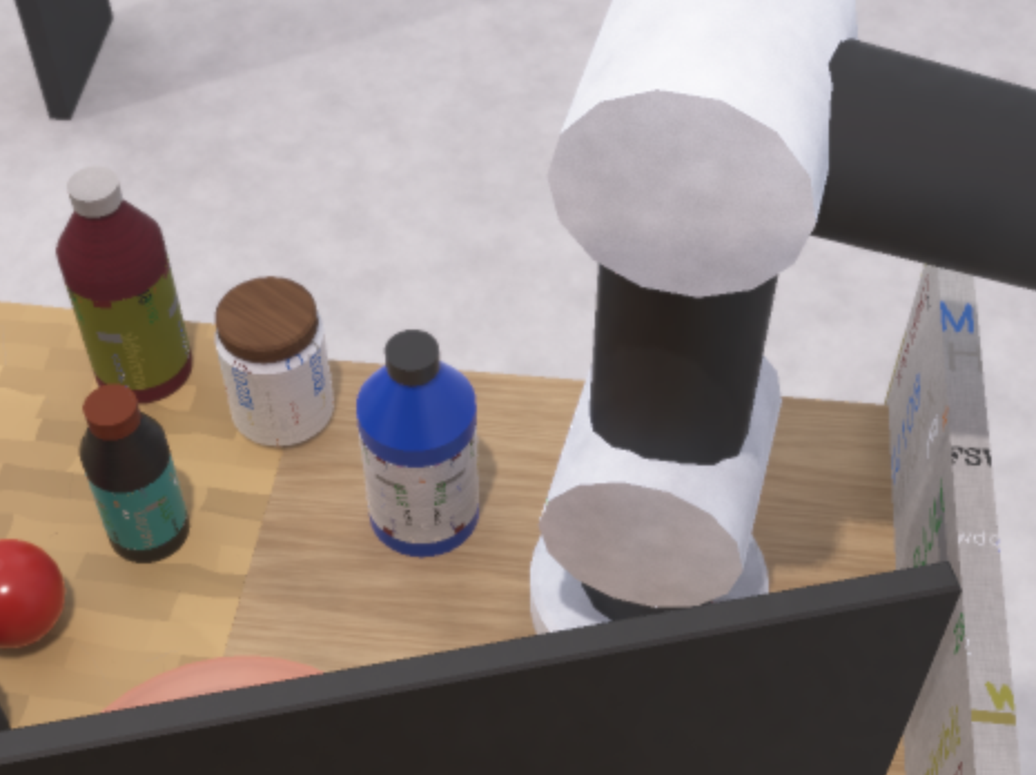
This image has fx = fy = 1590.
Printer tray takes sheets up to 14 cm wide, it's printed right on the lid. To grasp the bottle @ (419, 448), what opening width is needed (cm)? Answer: 6.4
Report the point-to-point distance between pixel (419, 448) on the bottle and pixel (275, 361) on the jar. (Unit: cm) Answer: 12.6
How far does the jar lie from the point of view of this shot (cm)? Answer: 95.6
